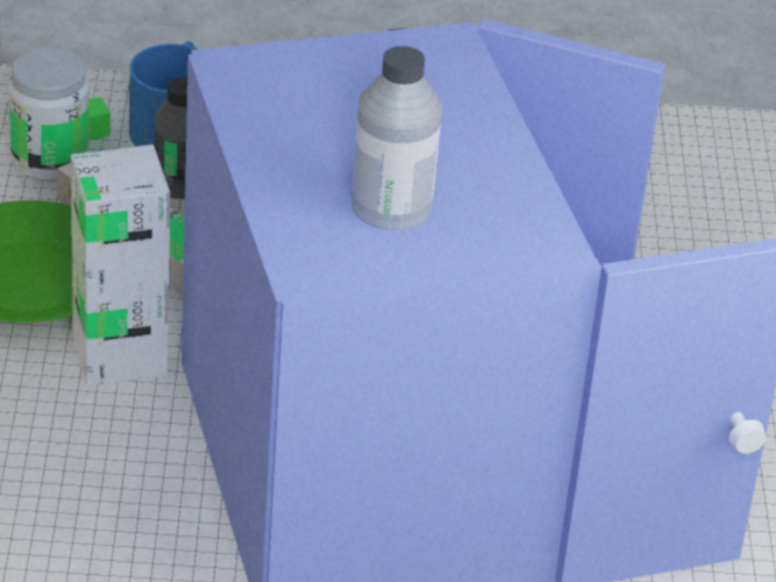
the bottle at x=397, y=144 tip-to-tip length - 0.14 m
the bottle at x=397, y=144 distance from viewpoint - 1.85 m
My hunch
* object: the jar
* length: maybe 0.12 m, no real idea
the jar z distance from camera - 2.42 m
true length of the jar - 0.13 m
